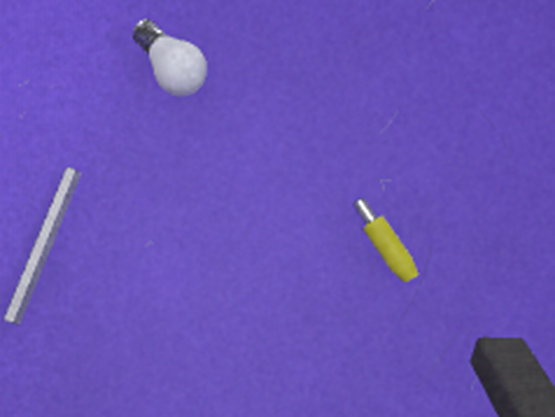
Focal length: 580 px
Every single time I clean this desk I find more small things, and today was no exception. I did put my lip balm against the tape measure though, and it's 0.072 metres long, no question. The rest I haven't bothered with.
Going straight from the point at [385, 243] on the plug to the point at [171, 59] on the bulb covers 0.116 metres.
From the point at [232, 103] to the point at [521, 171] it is 0.129 metres.
